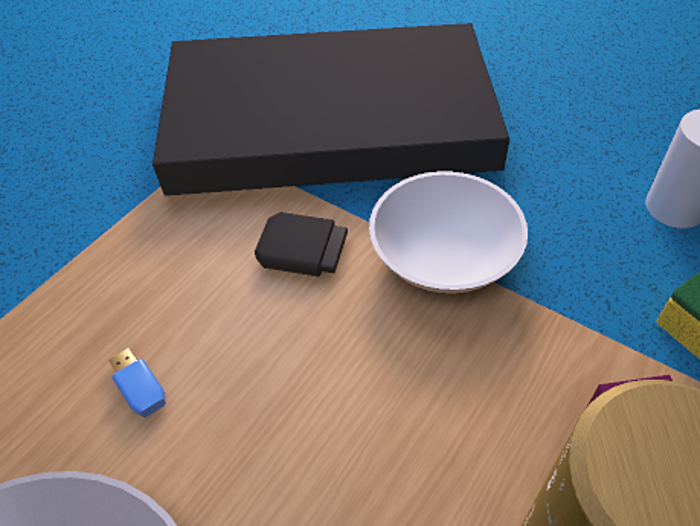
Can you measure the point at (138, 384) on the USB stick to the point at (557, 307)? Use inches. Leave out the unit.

9.4

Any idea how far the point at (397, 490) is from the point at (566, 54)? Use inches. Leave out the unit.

15.5

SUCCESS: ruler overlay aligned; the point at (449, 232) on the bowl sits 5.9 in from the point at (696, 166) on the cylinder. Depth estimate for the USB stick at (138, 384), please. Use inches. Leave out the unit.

13.5

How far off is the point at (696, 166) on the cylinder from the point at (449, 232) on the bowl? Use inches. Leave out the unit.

5.9

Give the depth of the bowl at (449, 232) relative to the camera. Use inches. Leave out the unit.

16.1

